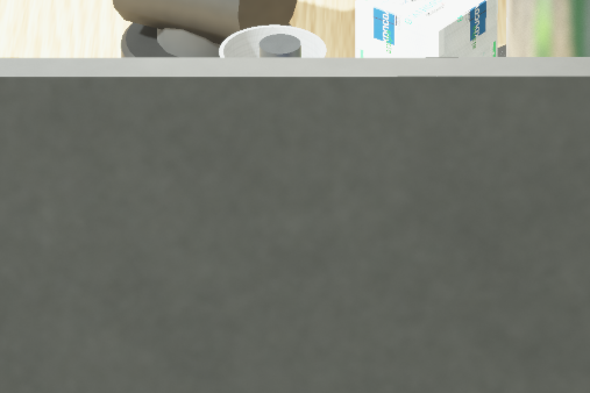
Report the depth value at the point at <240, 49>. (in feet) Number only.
11
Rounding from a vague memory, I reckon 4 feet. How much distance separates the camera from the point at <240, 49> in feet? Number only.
11
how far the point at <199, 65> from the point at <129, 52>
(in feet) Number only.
4
